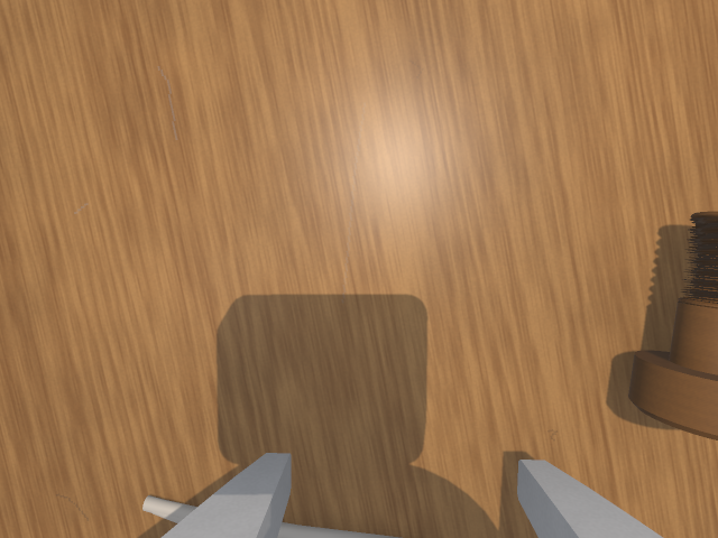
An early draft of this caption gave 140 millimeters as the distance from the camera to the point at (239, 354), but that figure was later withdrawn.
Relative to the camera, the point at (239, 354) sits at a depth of 120 millimeters.
